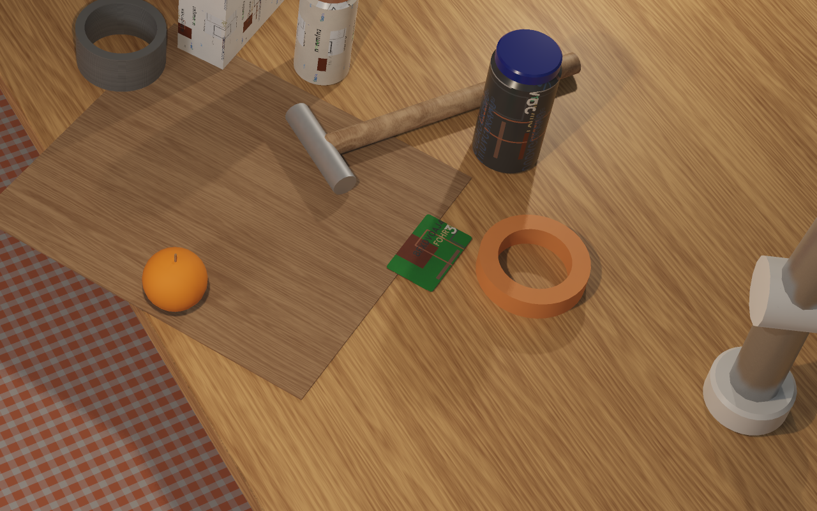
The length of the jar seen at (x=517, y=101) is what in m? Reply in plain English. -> Around 0.16 m, longest side.
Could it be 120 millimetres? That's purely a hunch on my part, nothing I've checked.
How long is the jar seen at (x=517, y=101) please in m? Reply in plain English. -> close to 0.16 m
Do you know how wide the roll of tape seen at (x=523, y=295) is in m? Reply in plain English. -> About 0.11 m across.
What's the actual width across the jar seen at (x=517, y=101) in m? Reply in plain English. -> That'd be about 0.07 m.
